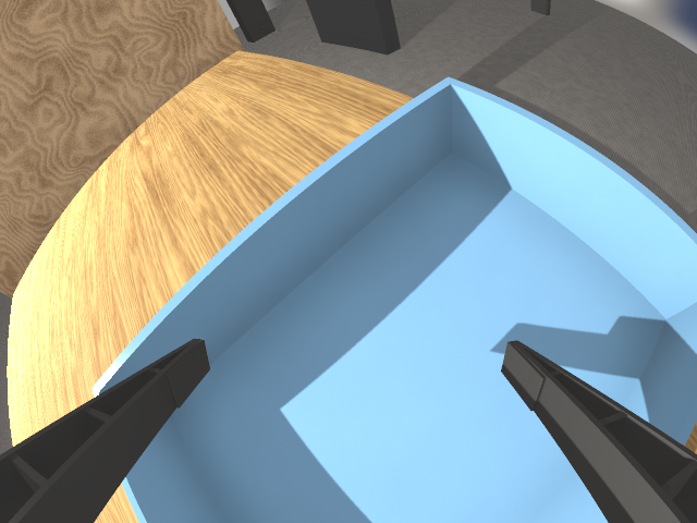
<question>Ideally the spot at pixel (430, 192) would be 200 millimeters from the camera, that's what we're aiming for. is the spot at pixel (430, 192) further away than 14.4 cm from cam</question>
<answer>yes</answer>
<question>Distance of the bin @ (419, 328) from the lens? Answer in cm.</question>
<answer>I'd say 15 cm.</answer>
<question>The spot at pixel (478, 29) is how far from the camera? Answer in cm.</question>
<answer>The camera is 146.2 cm from the spot at pixel (478, 29).</answer>
